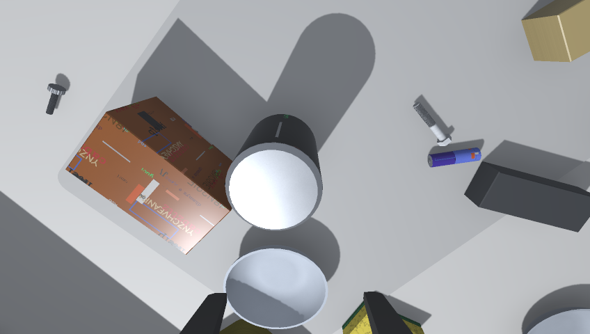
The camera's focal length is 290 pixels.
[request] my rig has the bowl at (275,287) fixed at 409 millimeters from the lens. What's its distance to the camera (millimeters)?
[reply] 409 mm.
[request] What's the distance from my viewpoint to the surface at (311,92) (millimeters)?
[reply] 311 mm.
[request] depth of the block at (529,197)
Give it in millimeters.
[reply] 316 mm.
